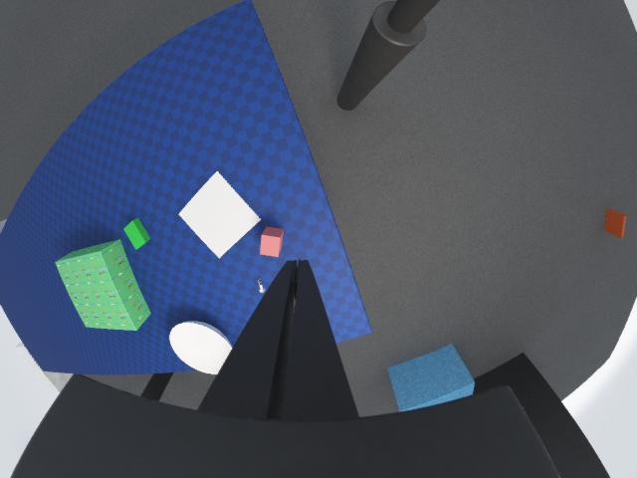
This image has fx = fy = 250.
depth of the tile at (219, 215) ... 394 millimeters.
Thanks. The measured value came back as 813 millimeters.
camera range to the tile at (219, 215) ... 813 millimeters.
